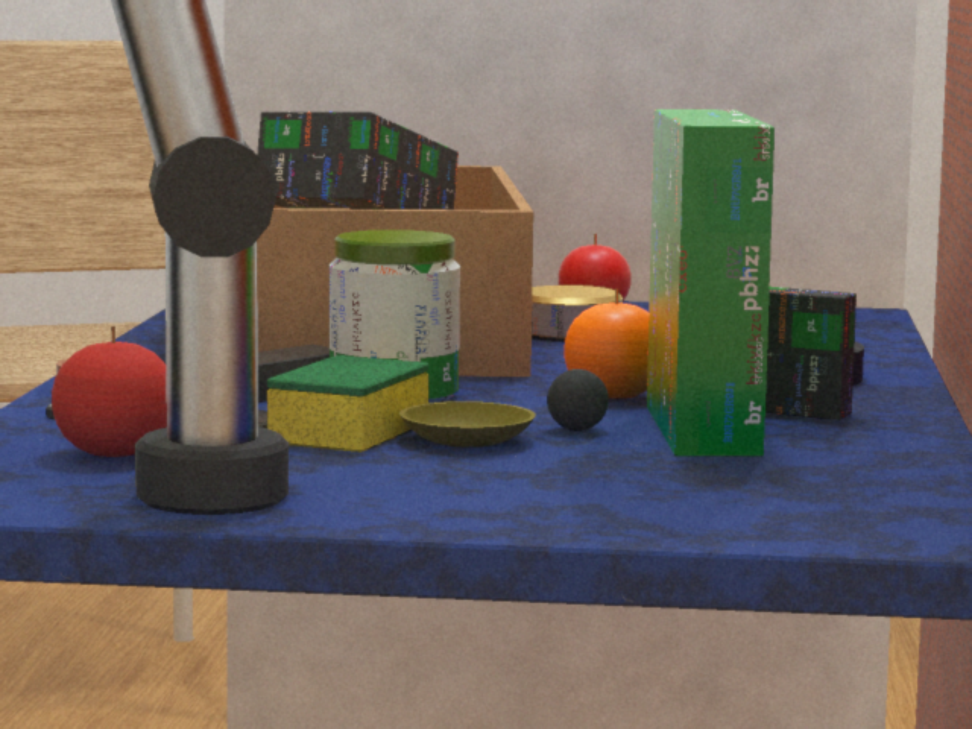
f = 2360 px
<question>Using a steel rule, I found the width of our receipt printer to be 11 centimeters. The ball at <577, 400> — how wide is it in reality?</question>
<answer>About 4 centimeters</answer>
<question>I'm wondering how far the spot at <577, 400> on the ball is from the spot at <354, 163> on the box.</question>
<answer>About 38 centimeters</answer>
